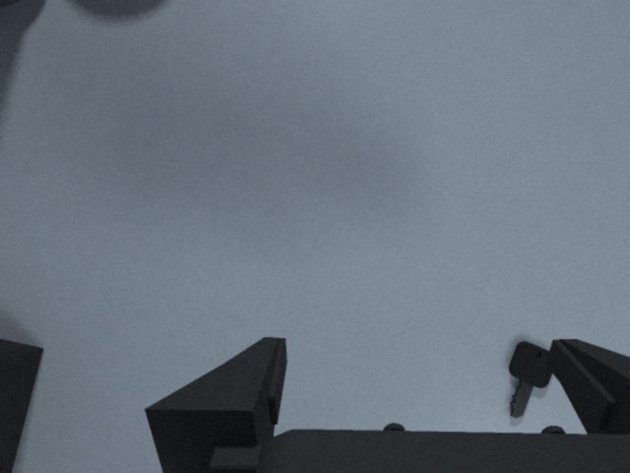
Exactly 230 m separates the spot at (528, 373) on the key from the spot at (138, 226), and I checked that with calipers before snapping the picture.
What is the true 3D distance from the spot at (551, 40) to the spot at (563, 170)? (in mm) approx. 79 millimeters
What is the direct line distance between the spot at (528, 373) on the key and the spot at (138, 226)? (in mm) 230 m can't be right. It looks like about 234 millimeters.
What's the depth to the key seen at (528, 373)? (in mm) approx. 183 millimeters
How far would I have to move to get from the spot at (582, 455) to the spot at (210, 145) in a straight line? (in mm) approx. 206 millimeters
